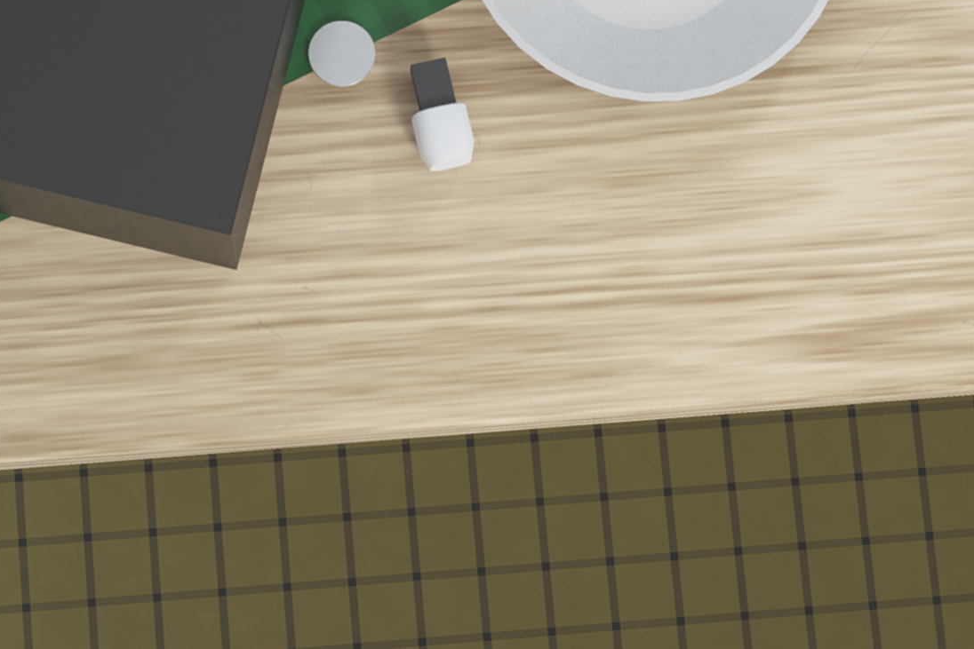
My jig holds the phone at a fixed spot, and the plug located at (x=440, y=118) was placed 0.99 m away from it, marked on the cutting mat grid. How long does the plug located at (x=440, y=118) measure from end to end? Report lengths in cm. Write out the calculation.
Distance from the camera = 99.0 cm (as stated)
Endpoints: (426, 62), (451, 167)
Apparent size = sqrt((451 - 426)**2 + (167 - 62)**2) = 108 px
Focal length ~ 2500 px
Real size = distance from the camera * apparent size / focal length = 99.0 * 108 / 2500 = 4.3 cm
